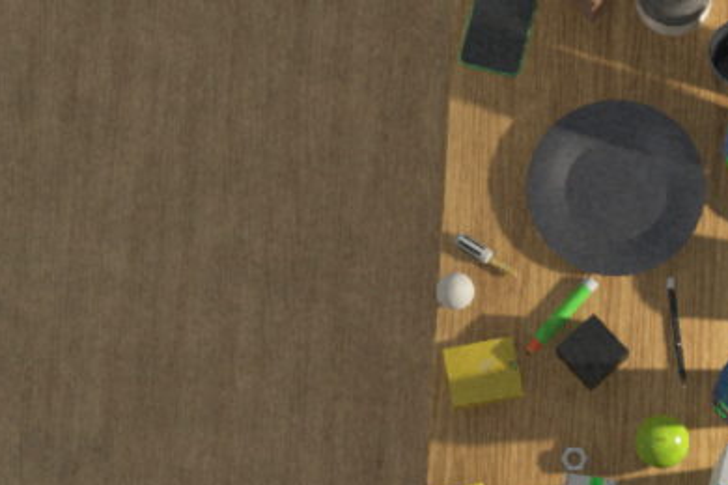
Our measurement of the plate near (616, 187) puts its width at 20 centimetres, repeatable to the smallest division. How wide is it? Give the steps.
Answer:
Real size = 20.0 cm, as given
Answer: 20.0 cm
